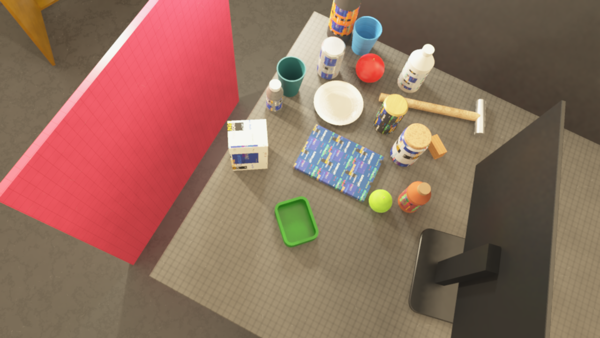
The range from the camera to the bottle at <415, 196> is 1083 millimetres.
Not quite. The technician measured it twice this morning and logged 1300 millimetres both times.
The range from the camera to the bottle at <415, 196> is 1300 millimetres.
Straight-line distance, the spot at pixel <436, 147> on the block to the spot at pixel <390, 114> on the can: 214 millimetres.
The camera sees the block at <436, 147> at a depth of 1444 millimetres.
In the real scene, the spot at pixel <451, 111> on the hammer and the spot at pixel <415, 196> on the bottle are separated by 398 millimetres, point to point.
